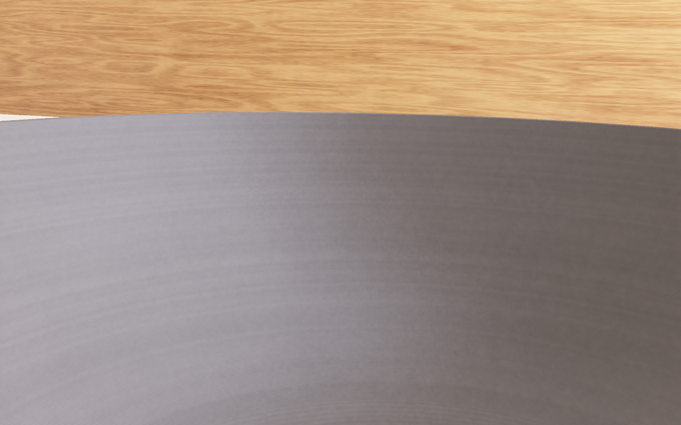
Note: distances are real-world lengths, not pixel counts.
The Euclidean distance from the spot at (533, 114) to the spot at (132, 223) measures 236.2 cm.
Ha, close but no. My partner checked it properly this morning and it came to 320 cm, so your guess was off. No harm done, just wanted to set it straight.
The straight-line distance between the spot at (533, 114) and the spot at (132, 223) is 320 cm.
